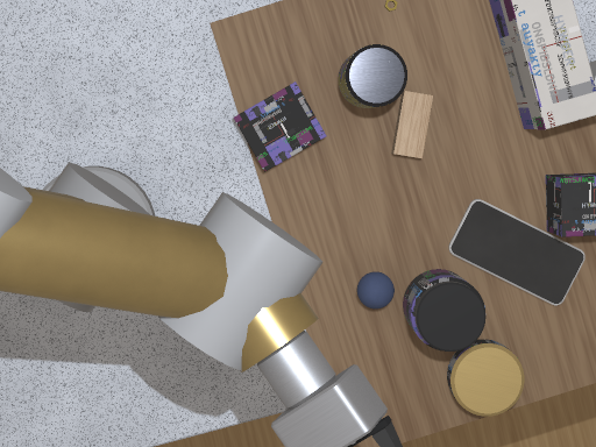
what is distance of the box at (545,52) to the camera 50.7 inches
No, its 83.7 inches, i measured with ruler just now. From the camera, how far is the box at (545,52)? 83.7 inches
